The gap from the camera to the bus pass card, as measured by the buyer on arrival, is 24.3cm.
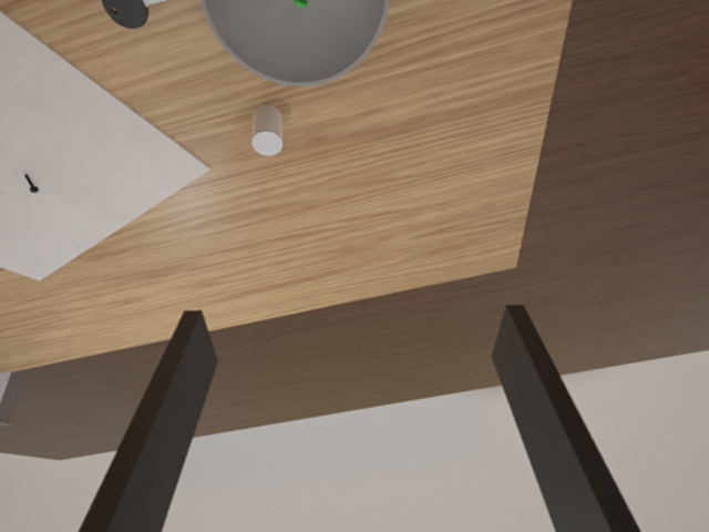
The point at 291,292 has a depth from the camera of 62.5cm.
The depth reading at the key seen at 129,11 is 27.6cm.
